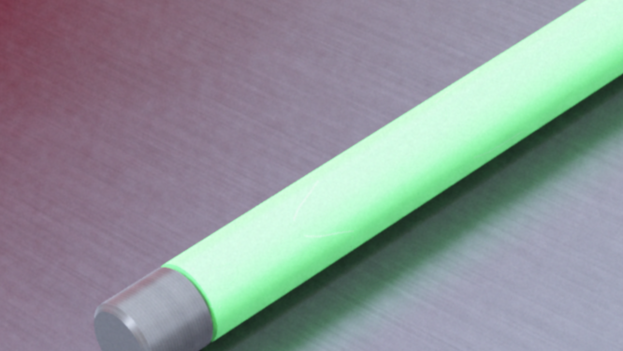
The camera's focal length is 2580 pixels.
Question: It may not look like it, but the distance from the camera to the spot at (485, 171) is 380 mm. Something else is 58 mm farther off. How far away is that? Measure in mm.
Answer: 438 mm.

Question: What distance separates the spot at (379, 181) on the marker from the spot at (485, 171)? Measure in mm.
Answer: 24 mm.

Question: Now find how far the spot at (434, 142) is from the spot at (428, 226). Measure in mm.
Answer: 12 mm.

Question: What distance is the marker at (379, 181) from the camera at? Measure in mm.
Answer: 363 mm.

